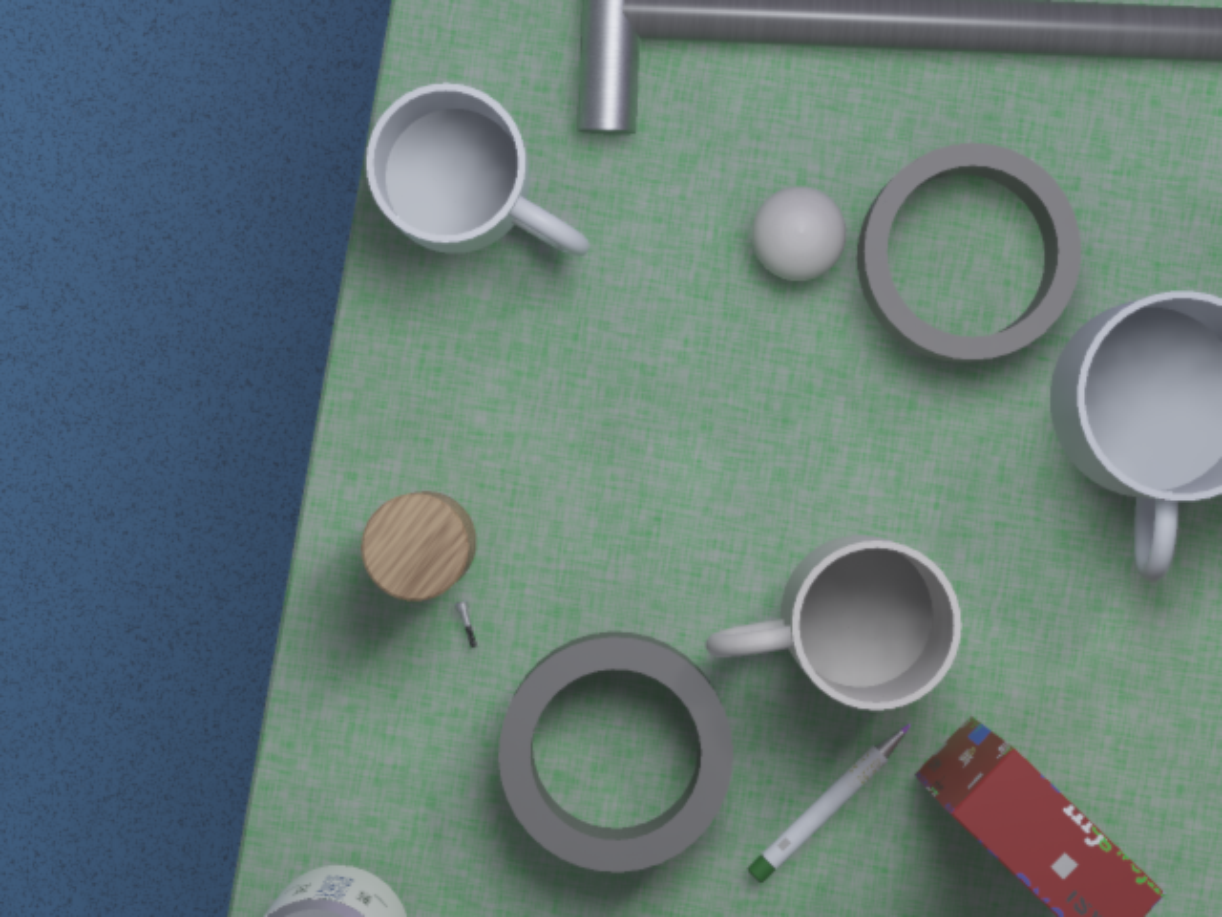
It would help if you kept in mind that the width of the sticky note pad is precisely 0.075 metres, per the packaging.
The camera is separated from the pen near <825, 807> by 1.5 metres.
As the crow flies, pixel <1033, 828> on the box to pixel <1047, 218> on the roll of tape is 0.3 metres.
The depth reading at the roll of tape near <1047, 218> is 1.5 metres.
